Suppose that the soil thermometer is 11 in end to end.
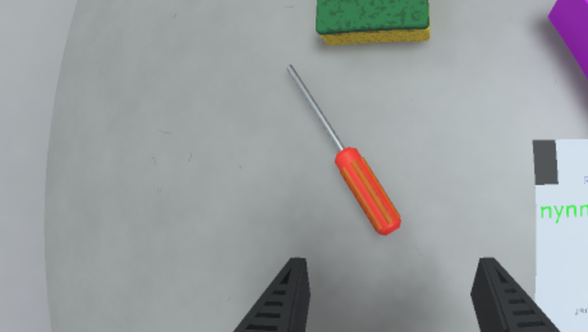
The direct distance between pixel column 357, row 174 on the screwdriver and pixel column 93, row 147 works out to 10 in.
